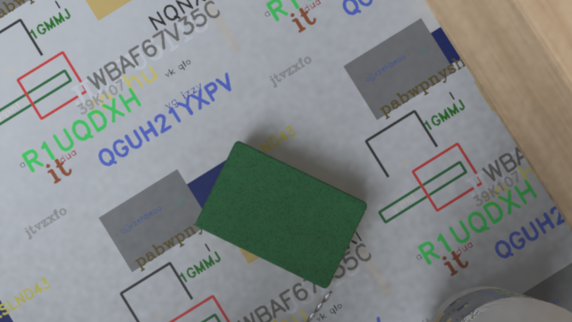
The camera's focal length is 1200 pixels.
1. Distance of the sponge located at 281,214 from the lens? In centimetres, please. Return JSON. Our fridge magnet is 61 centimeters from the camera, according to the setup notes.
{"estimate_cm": 71}
